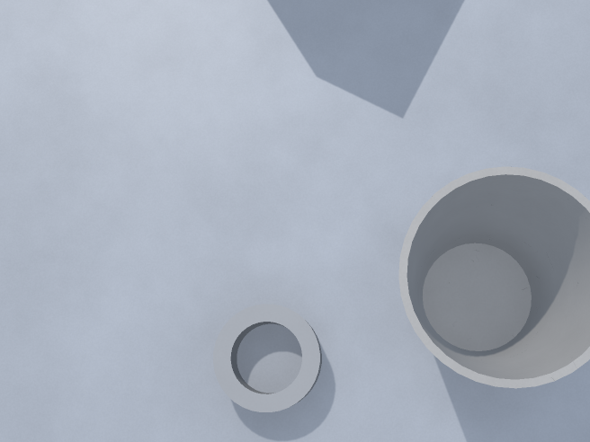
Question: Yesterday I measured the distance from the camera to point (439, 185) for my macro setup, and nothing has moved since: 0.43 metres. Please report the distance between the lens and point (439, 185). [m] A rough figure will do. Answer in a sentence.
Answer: The camera is 0.43 metres from point (439, 185).

